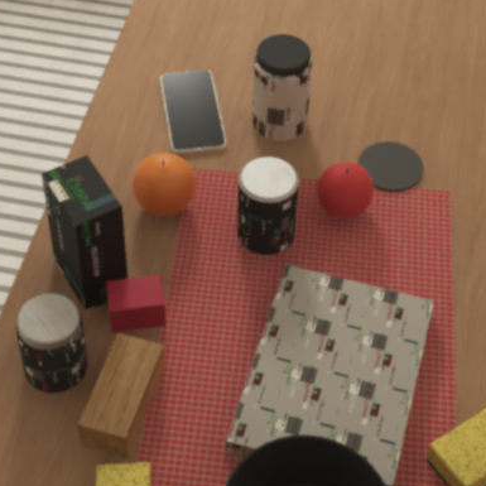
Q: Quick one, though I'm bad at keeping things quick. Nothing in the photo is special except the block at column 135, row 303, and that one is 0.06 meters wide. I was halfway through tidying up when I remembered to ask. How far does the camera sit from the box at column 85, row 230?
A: 1.28 meters
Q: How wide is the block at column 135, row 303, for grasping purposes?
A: 0.06 meters
